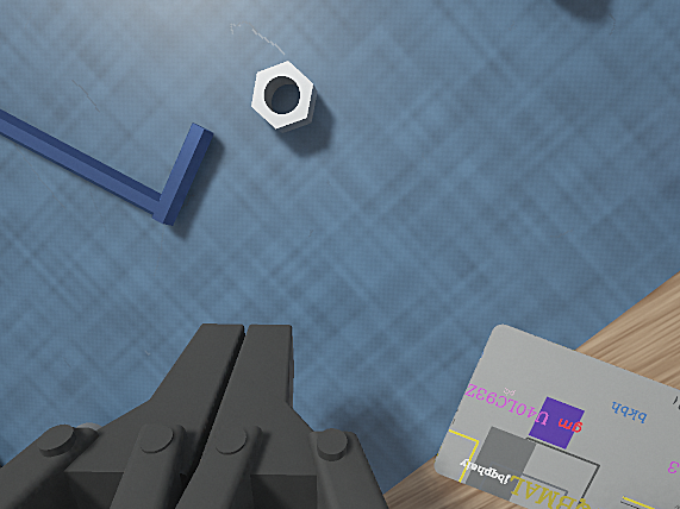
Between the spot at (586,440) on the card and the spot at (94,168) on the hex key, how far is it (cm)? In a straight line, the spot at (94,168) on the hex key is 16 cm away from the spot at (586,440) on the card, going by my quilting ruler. 16
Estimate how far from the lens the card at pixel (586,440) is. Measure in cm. 11.6
